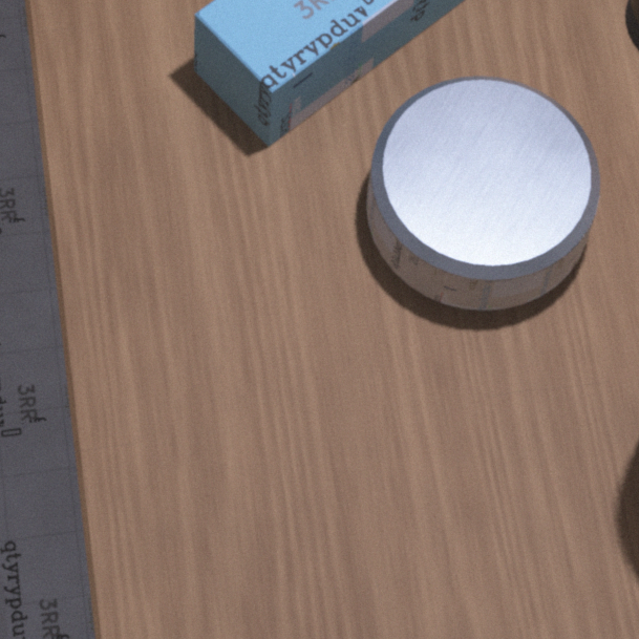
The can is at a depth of 90 cm.
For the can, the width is 8.3 cm.
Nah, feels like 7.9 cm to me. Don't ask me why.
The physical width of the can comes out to 8.3 cm.
